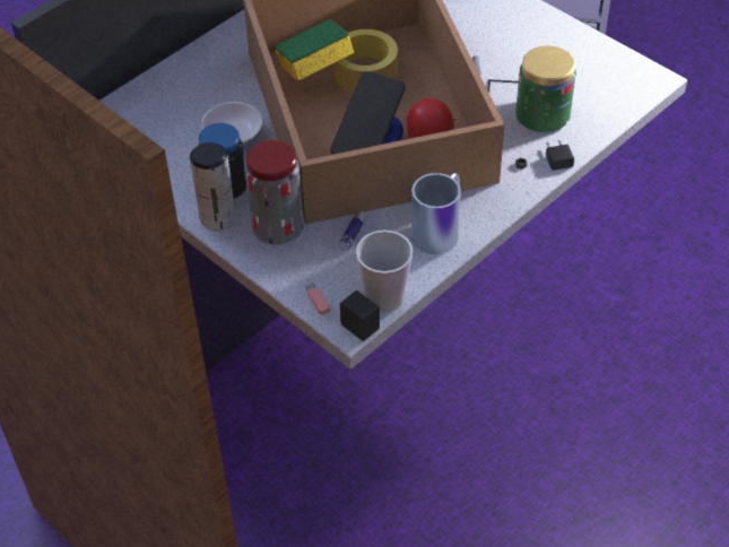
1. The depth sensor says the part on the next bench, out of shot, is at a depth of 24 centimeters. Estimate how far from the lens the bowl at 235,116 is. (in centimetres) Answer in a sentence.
It's about 210 centimeters away.
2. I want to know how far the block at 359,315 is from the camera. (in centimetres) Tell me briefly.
Roughly 178 centimeters from the viewpoint.
